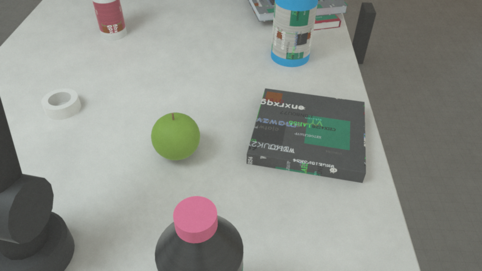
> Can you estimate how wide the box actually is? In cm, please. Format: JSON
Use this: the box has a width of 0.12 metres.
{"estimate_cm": 12}
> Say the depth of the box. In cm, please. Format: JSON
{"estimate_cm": 42.8}
